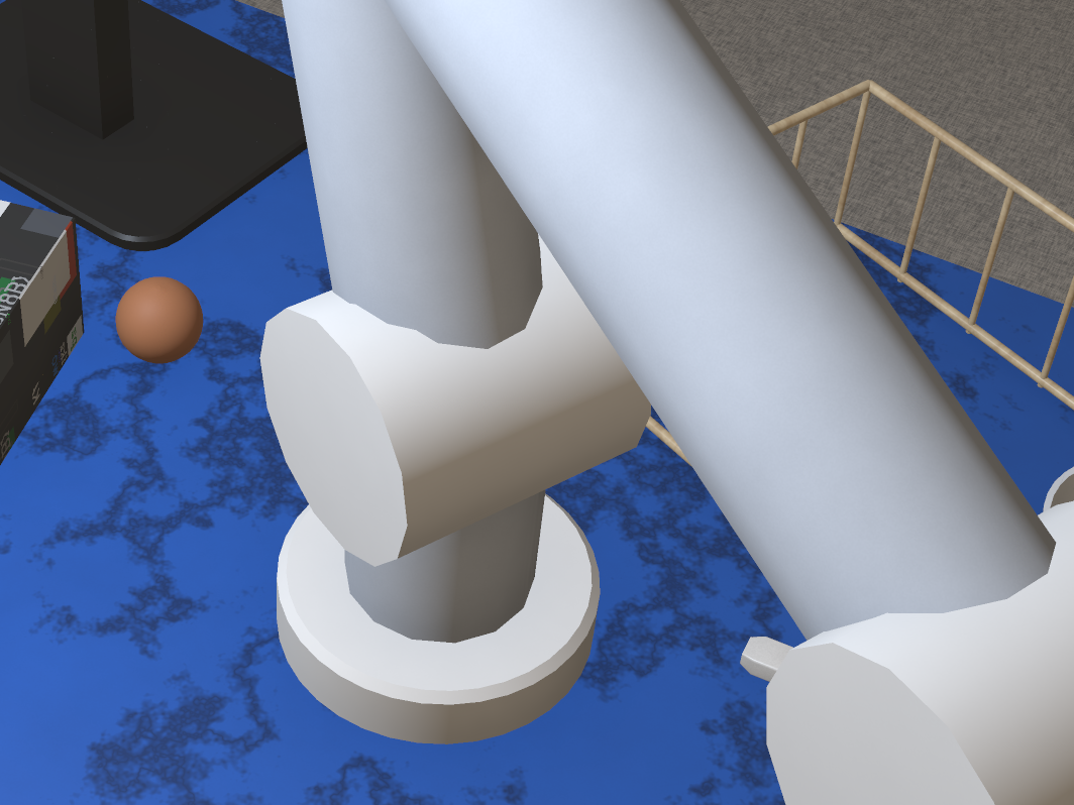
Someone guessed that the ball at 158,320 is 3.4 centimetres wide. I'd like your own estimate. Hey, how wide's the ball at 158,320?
4.2 centimetres

